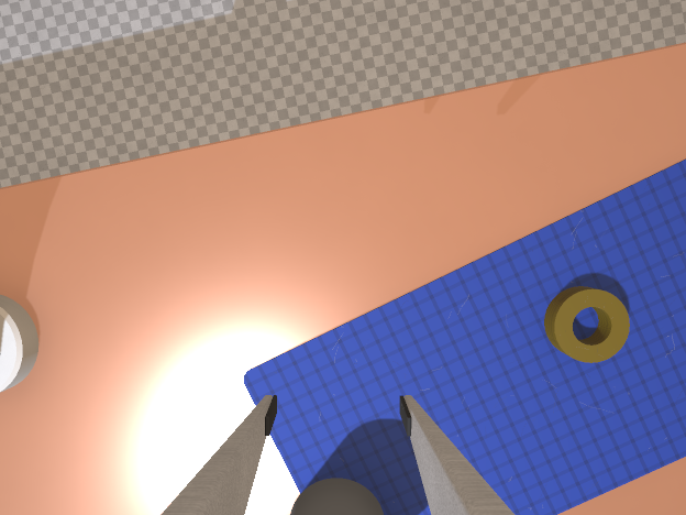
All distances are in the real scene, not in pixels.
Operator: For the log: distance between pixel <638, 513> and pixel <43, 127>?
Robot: Approx. 56.6 inches
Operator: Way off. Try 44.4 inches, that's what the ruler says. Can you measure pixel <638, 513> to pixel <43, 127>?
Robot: 44.4 inches
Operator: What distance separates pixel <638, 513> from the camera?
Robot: Approx. 12.1 inches
